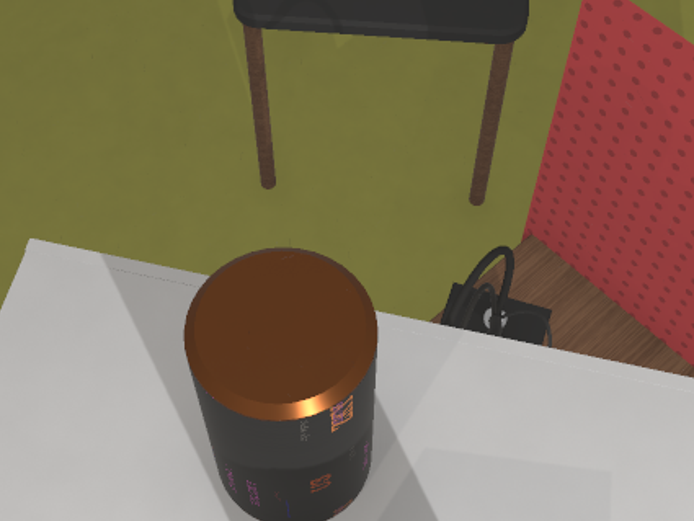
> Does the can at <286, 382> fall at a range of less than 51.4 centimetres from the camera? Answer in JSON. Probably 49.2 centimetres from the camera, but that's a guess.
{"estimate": true}
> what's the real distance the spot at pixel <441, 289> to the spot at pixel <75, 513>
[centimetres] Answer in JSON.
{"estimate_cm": 155.4}
